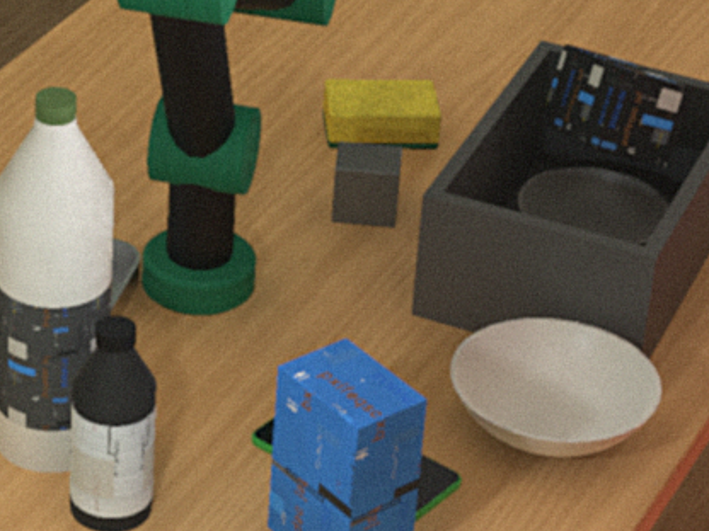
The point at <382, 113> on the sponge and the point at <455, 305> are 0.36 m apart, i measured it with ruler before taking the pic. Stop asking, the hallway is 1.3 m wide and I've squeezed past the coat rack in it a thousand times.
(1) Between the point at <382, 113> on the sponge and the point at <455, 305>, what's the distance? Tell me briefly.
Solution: 0.36 m
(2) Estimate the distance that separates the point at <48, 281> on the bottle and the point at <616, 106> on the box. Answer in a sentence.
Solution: I get 0.71 m.
